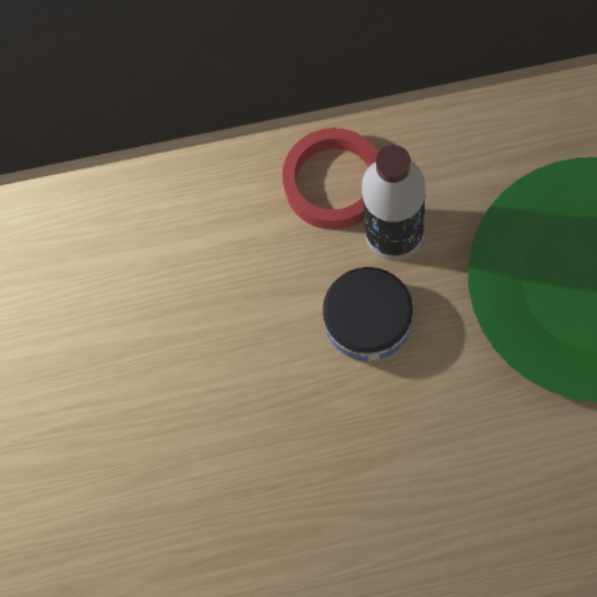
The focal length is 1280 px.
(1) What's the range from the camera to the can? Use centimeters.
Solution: Roughly 119.1 cm
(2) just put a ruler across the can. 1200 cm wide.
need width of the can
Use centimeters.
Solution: It looks closer to 8.3 cm, so I'd double-check that 1200 cm.
